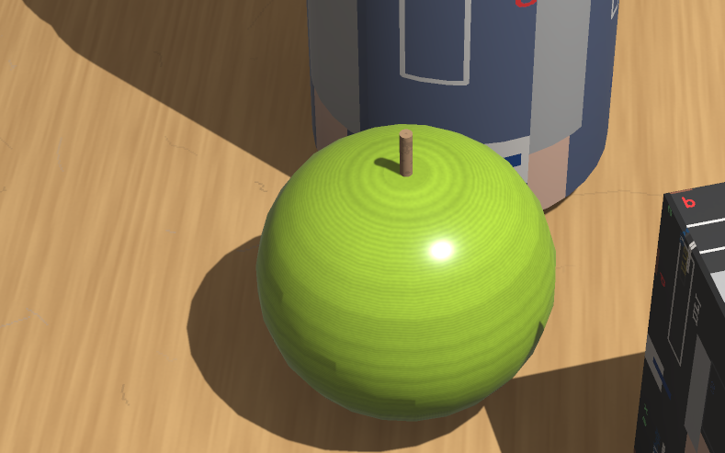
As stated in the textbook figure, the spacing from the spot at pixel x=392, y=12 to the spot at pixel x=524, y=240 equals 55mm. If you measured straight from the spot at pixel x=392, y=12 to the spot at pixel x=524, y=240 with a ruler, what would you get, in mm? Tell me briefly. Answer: It comes to 55mm.
